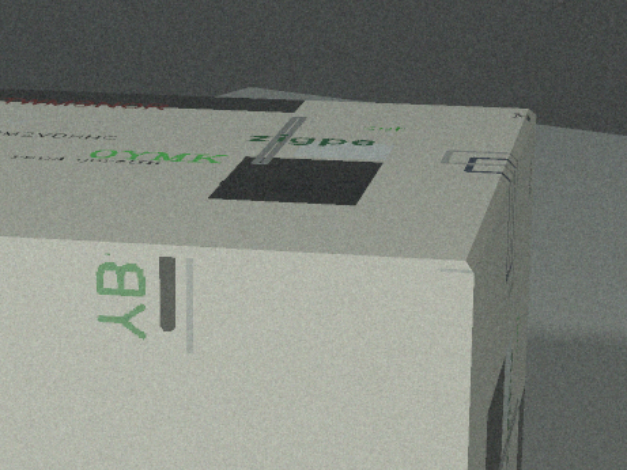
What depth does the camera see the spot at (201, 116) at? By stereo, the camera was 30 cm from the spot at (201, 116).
30 cm

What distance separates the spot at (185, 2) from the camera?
365.9 cm

